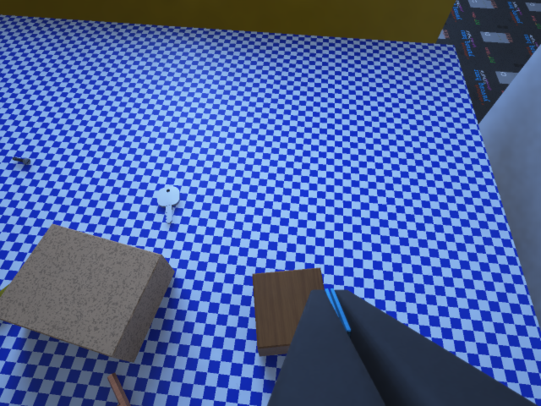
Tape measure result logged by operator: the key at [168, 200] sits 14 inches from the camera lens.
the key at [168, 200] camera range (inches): 14
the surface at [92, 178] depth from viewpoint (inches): 14.8
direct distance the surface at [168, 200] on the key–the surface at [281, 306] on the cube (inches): 7.2
